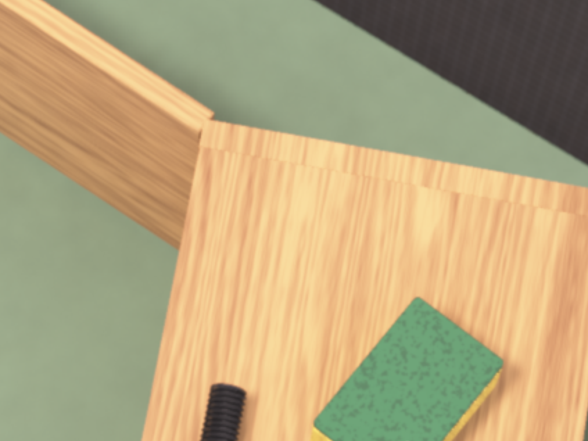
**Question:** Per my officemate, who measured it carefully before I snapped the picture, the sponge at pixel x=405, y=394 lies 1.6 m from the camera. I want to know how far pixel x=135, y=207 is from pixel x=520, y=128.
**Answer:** 0.25 m

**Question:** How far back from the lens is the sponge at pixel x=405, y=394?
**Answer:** 1.6 m

